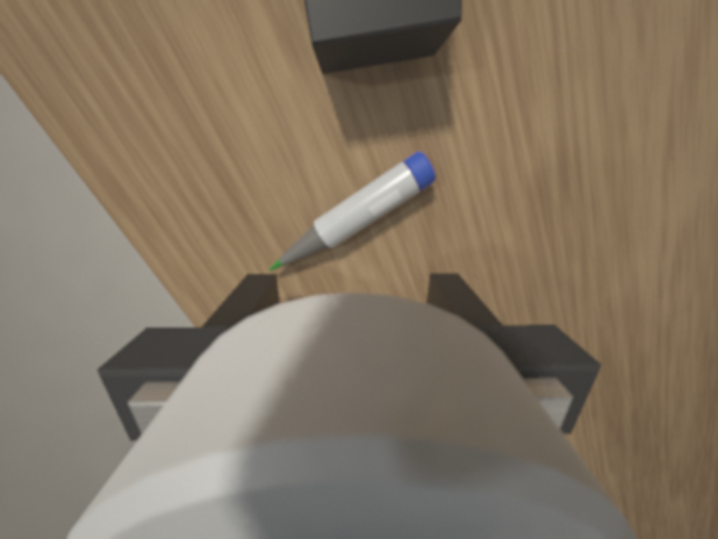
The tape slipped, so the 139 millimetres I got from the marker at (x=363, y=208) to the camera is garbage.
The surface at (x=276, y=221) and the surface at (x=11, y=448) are 2457 millimetres apart.
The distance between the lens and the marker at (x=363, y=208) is 118 millimetres.
